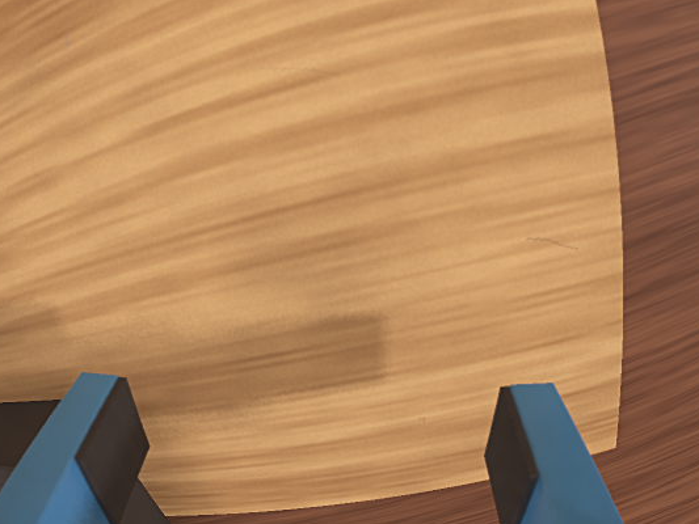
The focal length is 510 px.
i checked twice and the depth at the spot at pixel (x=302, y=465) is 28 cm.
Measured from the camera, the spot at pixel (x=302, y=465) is 28 cm away.
